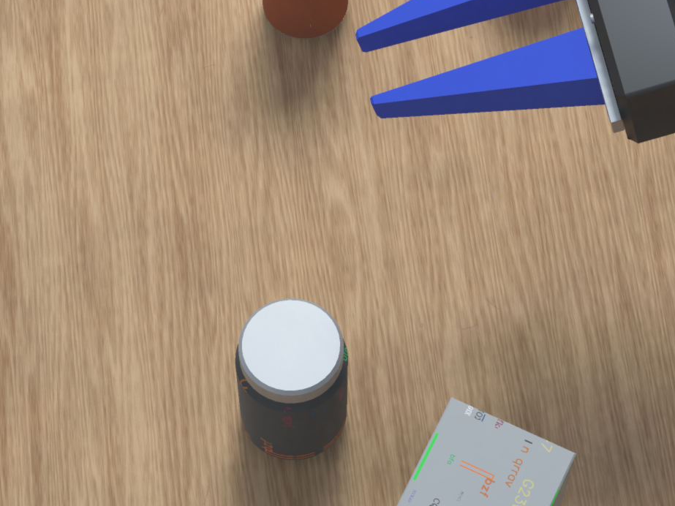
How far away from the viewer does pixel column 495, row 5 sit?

41.9 in

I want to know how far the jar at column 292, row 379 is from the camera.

43.7 in

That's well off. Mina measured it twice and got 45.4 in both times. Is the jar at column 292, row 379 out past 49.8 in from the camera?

No

